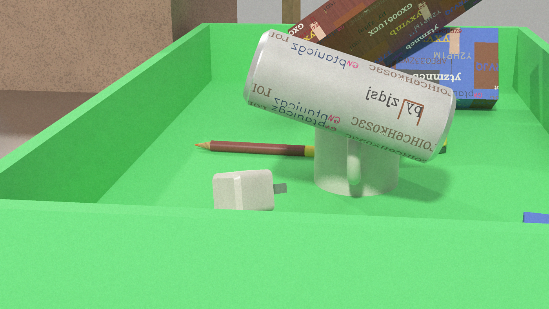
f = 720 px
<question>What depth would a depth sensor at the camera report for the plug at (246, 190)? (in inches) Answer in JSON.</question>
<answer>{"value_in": 16.9}</answer>
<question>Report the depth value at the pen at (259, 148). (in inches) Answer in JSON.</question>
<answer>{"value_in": 25.3}</answer>
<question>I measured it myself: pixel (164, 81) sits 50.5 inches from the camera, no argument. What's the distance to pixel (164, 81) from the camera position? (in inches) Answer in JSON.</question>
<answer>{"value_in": 50.5}</answer>
